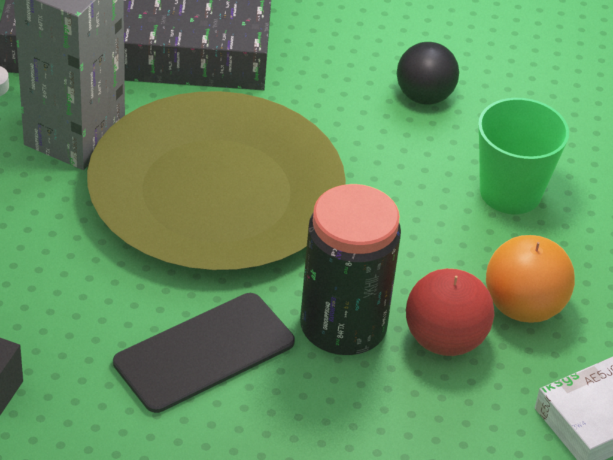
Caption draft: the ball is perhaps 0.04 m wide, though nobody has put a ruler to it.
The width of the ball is 0.07 m.
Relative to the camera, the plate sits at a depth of 1.76 m.
